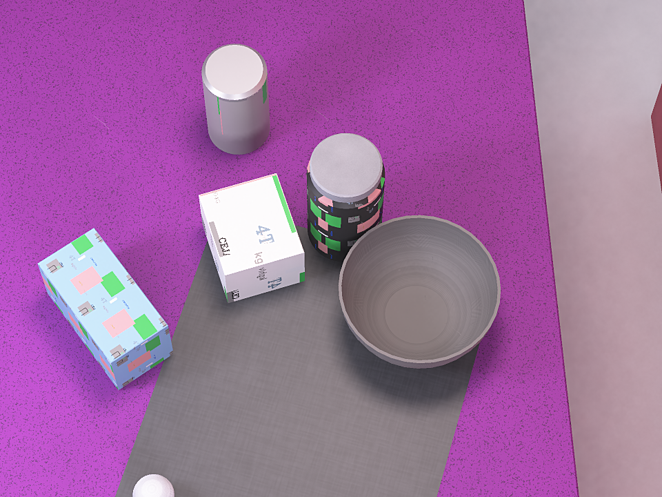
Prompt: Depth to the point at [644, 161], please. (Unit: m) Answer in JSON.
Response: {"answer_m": 2.59}

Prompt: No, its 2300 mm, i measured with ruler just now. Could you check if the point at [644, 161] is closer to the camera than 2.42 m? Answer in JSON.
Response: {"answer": true}

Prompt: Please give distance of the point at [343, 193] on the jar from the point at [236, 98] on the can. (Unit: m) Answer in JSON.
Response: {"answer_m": 0.15}

